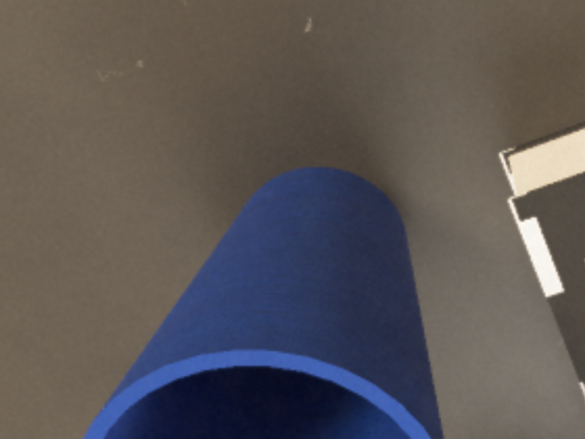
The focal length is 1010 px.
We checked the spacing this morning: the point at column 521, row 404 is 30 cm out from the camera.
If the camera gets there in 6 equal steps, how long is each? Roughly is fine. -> 5 cm
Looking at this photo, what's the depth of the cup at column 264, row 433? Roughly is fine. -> 25 cm
